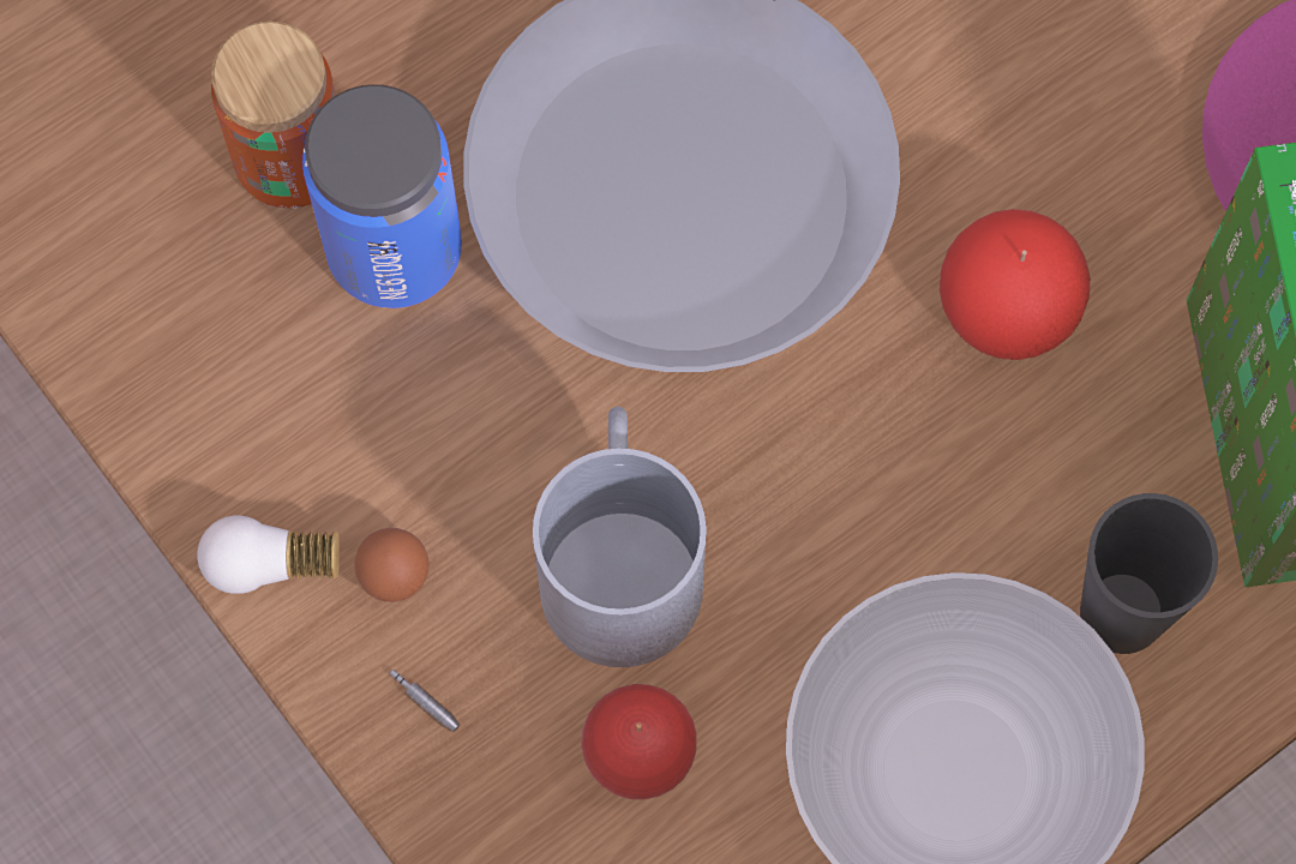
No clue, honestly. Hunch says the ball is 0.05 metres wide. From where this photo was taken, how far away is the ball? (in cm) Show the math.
Real size ≈ 3.9 cm
Edge pixels: (365, 591), (417, 539)
Size in the image = √((417 − 365)² + (591 − 539)²) = 74 px
Focal length ≈ 3190 px
Depth = focal length × real size / size in the image = 3190 × 3.9 / 74 = 168.1 cm
